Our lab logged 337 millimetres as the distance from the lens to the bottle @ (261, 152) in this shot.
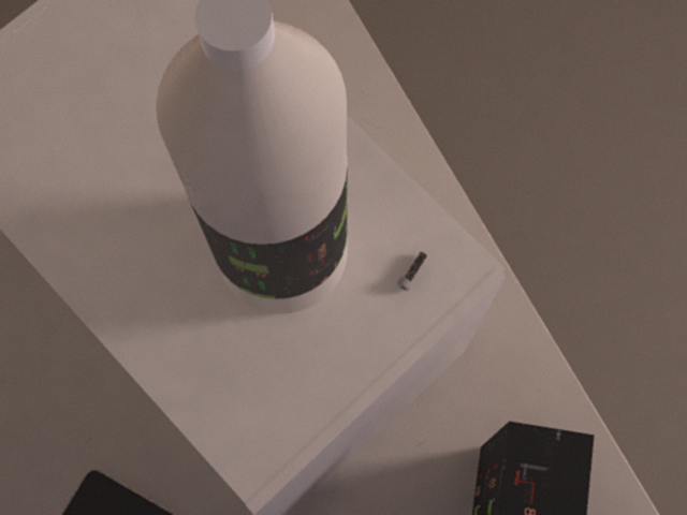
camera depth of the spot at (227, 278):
493 millimetres
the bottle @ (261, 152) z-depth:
337 millimetres
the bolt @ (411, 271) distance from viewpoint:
517 millimetres
